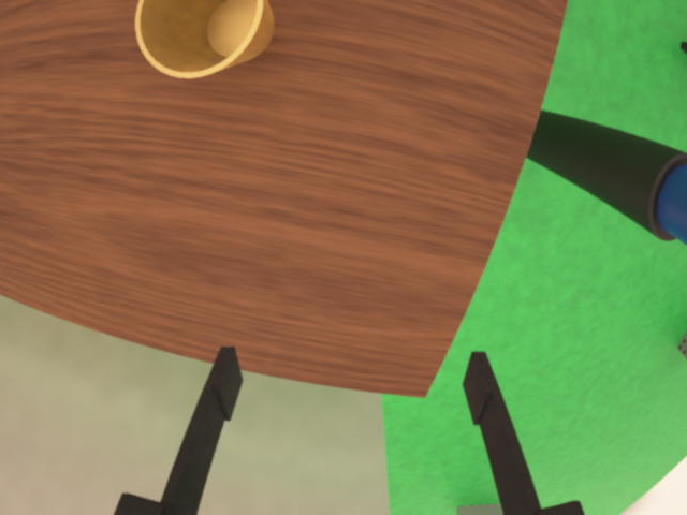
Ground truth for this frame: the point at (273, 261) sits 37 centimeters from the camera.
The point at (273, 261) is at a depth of 37 centimeters.
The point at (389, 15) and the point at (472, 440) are 265 centimeters apart.
